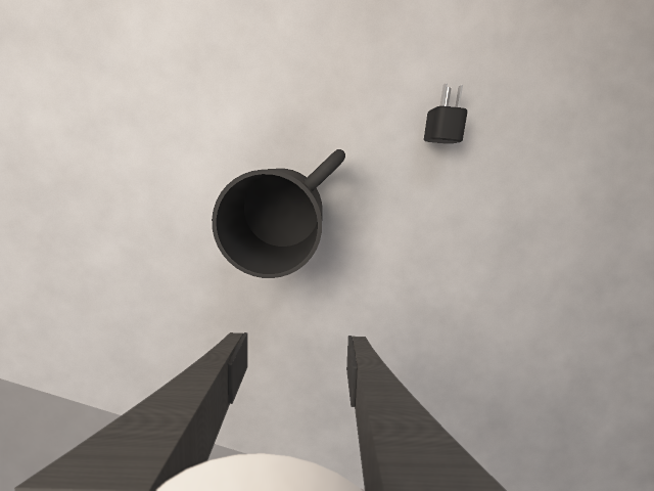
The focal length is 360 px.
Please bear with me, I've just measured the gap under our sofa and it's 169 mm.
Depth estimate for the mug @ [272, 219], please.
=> It's about 332 mm away.
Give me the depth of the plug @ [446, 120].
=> Depth: 286 mm.
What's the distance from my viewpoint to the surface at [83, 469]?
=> It's 81 mm away.
